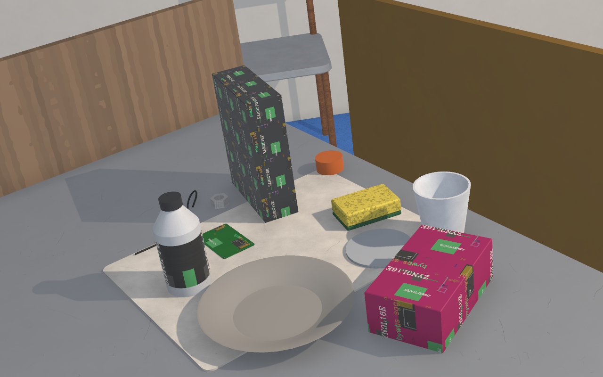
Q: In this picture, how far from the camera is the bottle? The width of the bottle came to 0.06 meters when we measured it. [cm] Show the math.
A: Actual size = 6.0 cm (your figure)
Opposite edges: (157, 249), (203, 238)
Size in pixels = √((203 - 157)² + (249 - 238)²) = 47 px
Focal length ≈ 820 px
Distance = focal length · actual size / size in pixels = 820 · 6.0 / 47 = 104.7 cm
